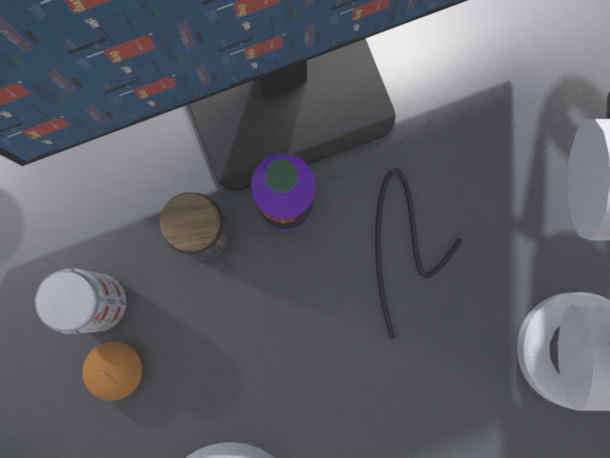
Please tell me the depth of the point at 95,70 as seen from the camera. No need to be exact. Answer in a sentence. The z-distance from the camera to the point at 95,70 is 25 inches.
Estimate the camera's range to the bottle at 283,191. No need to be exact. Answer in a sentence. The depth of the bottle at 283,191 is 28 inches.
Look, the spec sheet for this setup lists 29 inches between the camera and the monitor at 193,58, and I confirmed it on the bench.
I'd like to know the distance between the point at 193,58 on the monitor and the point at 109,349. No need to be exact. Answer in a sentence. A string stretched from the point at 193,58 on the monitor to the point at 109,349 would measure 14 inches.
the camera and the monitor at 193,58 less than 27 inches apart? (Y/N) N
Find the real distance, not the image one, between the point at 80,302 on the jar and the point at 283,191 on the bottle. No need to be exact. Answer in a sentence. The vector from the point at 80,302 on the jar to the point at 283,191 on the bottle has a length of 10 inches.
